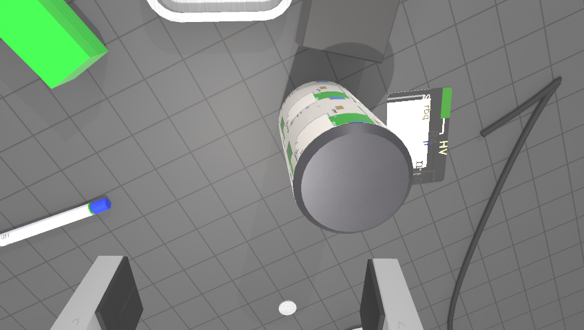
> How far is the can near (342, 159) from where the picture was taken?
197 millimeters
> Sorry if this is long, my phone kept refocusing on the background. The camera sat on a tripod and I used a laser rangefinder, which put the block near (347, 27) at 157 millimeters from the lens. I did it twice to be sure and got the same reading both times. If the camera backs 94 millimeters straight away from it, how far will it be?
251 millimeters
